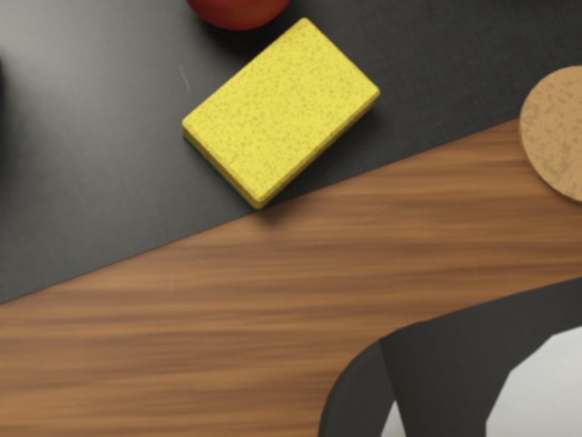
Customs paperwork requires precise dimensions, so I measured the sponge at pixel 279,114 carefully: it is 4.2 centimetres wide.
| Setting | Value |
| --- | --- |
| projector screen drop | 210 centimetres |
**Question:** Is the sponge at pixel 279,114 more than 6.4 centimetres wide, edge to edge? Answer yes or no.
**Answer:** no

